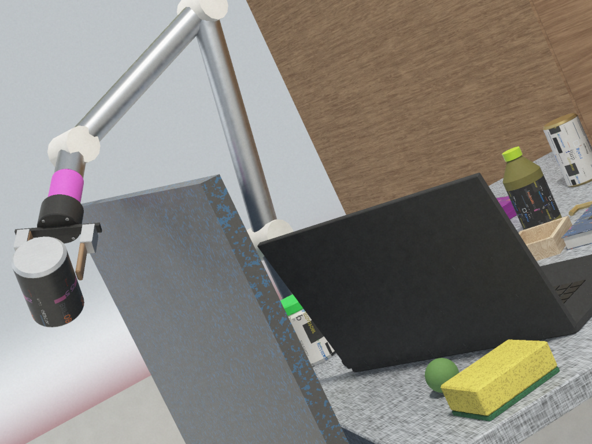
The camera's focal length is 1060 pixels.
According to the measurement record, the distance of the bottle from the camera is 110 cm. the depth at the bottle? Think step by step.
Depth = 110.0 cm, as given
Answer: 110.0 cm
